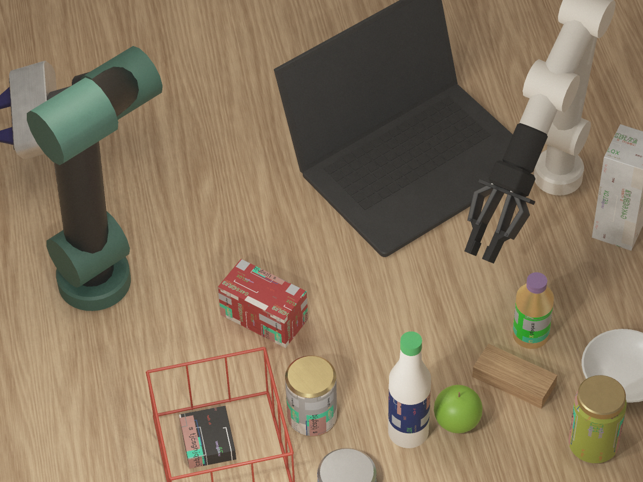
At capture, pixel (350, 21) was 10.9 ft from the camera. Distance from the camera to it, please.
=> Depth: 10.9 ft.
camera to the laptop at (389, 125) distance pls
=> Depth: 10.3 ft.
